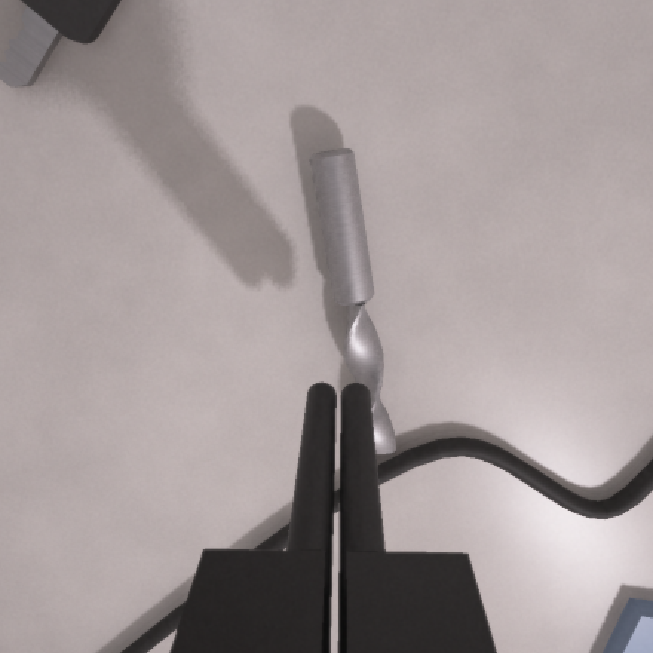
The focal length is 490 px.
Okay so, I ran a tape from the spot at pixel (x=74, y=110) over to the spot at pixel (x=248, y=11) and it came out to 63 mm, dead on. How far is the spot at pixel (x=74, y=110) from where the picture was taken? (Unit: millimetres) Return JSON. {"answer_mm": 153}
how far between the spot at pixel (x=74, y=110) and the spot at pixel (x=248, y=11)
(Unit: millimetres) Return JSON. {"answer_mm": 63}
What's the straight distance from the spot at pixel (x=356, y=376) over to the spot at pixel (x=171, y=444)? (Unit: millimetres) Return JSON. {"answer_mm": 80}
